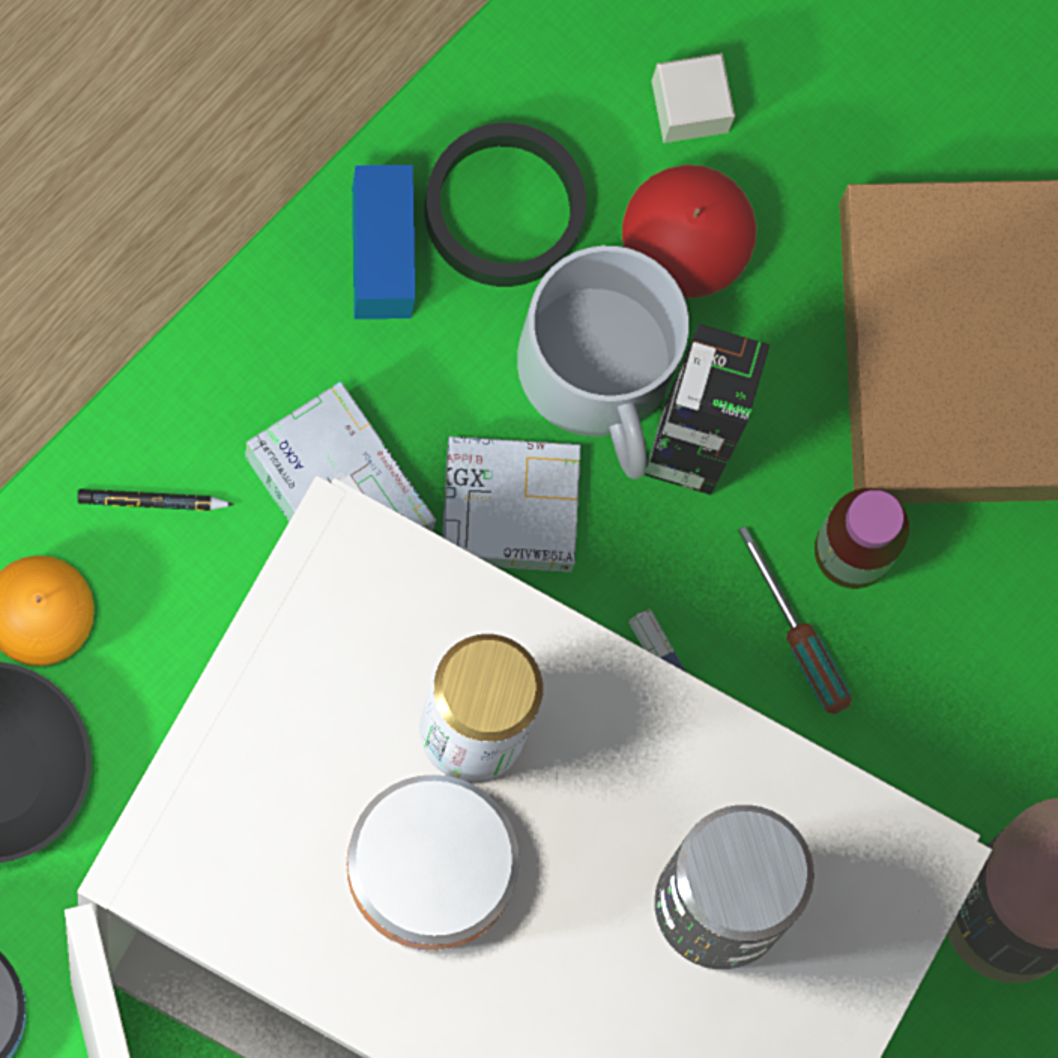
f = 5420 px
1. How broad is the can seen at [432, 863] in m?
About 0.08 m.
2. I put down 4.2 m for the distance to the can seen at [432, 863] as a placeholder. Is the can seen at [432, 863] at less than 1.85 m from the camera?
No.
